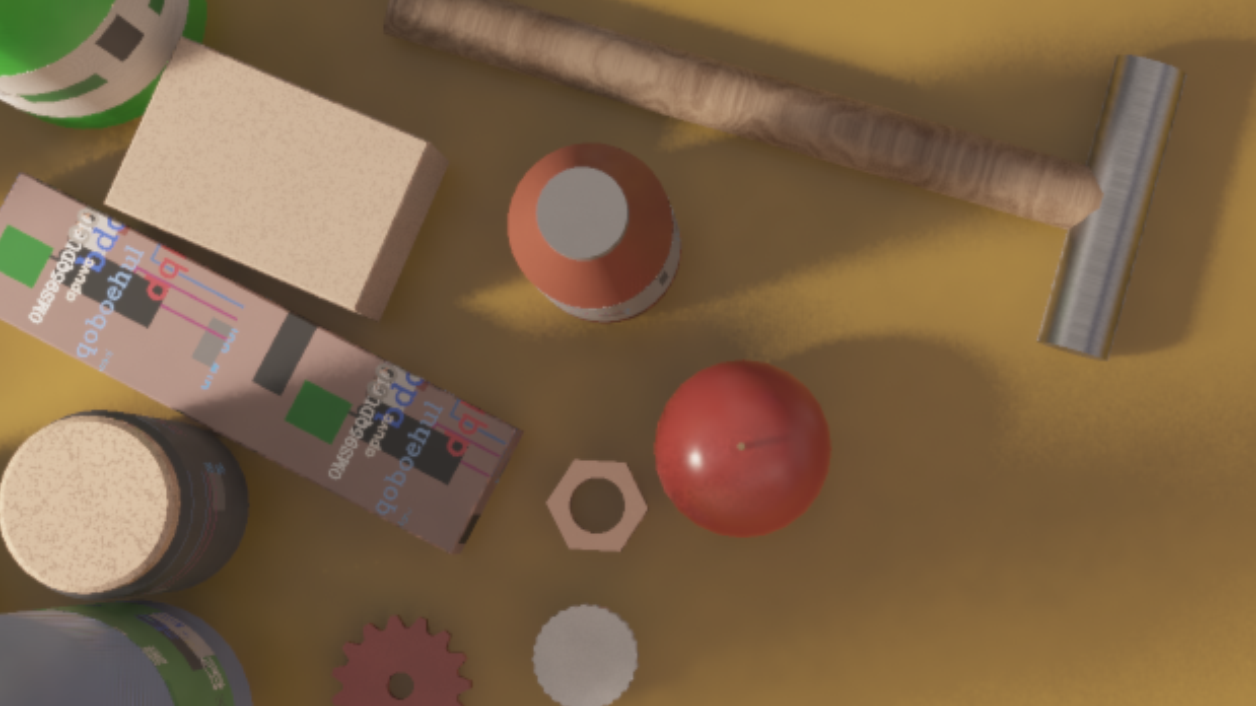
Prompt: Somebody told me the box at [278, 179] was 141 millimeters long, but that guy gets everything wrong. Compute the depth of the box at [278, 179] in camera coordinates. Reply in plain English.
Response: It's about 1240 millimeters away.

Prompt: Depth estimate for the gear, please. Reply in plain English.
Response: The camera is 1278 millimeters from the gear.

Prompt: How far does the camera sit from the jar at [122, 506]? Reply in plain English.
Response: Close to 1147 millimeters.

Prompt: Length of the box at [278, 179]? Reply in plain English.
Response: Maybe 105 millimeters.

